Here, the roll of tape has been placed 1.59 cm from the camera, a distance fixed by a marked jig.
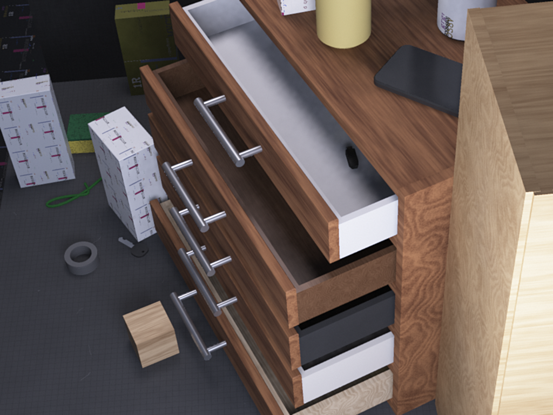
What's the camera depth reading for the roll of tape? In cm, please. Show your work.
1.59 cm can't be right, so I'll go by the picture.
Actual size ≈ 4.7 cm
Edge pixels: (66, 263), (97, 253)
Size in pixels = √((97 - 66)² + (263 - 253)²) = 33 px
Focal length ≈ 1090 px
Depth = focal length · actual size / size in pixels = 1090 · 4.7 / 33 = 155.2 cm
